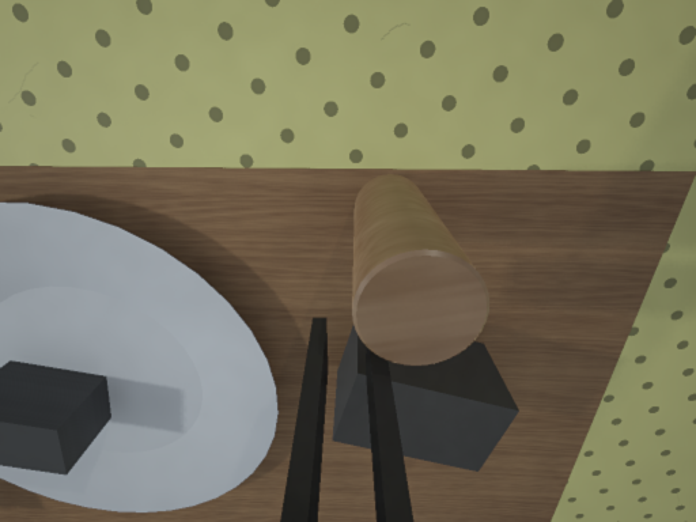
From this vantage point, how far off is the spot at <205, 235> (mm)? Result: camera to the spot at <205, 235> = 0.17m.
170 millimetres

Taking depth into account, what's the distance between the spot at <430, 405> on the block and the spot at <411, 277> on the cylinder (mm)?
97 millimetres

